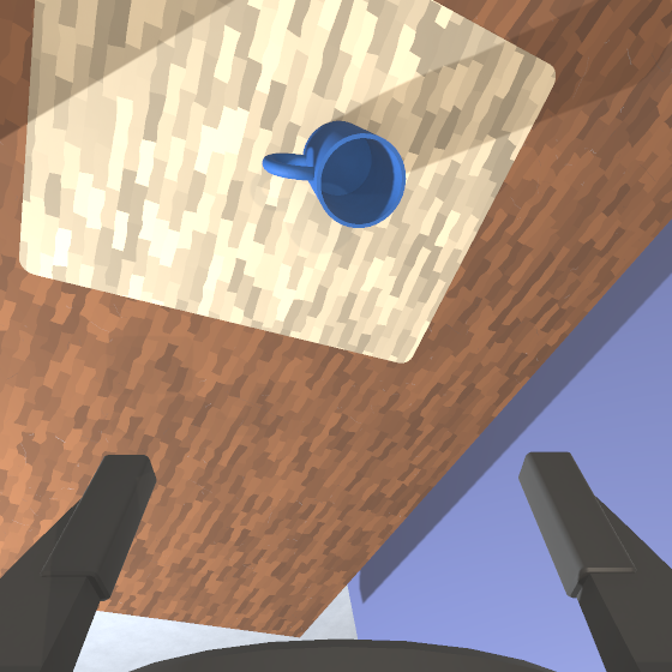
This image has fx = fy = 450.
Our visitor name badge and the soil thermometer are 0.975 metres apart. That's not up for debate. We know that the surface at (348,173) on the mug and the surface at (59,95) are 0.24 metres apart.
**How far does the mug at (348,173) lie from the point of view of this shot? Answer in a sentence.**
That's 0.413 metres.

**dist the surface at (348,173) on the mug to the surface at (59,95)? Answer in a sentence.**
You said it's 0.24 metres.

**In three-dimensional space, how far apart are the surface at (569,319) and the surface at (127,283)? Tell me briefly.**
Straight line: 0.502 metres.

